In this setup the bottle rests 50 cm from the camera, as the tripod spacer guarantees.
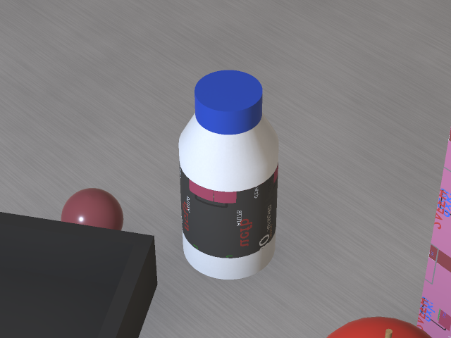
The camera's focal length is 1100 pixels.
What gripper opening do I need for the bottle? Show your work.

Distance from the camera = 50.0 cm (your figure)
Endpoints: (180, 174), (277, 174)
Apparent span = 277 - 180 = 97 px
Real span = distance from the camera · apparent span / focal length = 50.0 · 97 / 1100 = 4.4 cm
